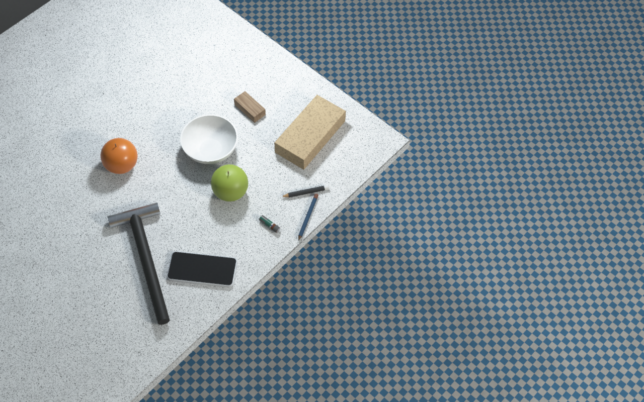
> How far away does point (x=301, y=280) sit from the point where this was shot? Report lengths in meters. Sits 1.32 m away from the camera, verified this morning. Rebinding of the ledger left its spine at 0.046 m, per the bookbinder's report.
1.32 m
